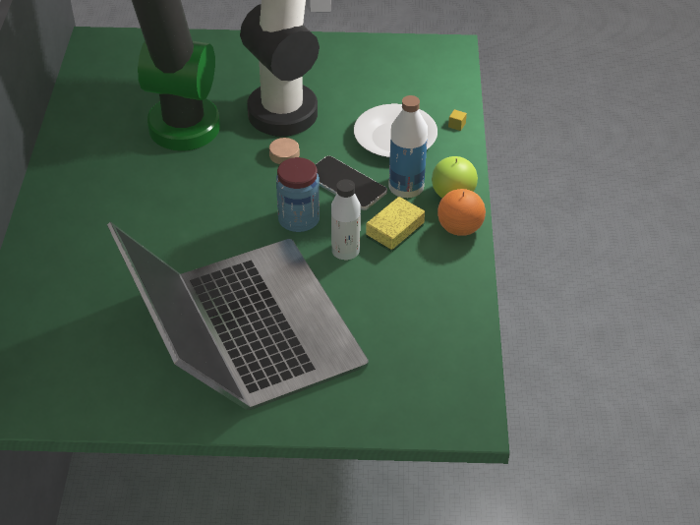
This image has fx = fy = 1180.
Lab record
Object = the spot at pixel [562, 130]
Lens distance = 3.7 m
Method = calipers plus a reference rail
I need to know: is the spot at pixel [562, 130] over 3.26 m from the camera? yep
